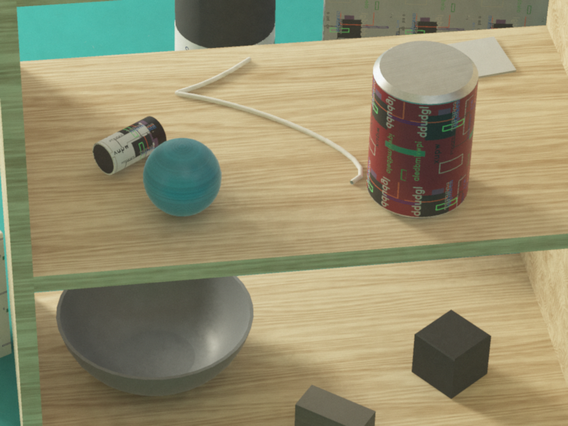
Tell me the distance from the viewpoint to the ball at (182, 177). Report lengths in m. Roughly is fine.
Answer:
1.6 meters
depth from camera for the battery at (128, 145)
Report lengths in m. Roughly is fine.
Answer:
1.7 meters
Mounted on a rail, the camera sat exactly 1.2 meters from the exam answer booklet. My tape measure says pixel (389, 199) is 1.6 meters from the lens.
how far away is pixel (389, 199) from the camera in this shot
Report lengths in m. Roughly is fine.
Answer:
1.6 meters
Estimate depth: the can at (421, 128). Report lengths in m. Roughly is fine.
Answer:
1.6 meters
